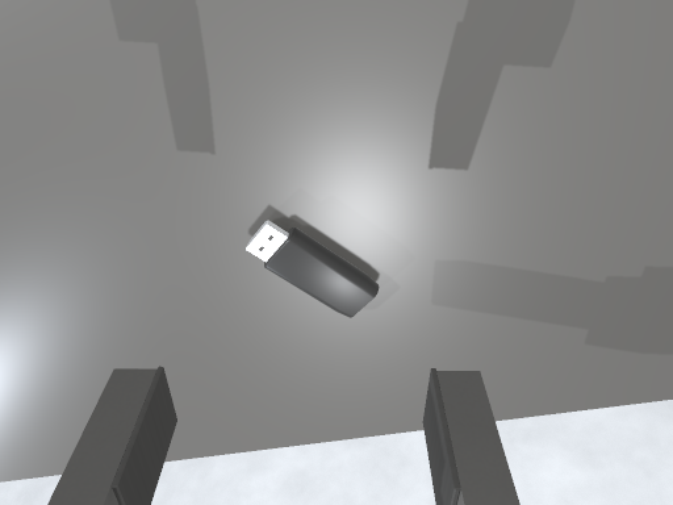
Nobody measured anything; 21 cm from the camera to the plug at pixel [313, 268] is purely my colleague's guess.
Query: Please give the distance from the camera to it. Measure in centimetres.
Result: 18.3
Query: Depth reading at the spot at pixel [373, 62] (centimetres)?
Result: 14.7
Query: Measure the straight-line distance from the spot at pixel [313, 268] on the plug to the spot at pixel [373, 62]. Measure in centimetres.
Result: 7.3
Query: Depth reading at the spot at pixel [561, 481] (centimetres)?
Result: 47.7
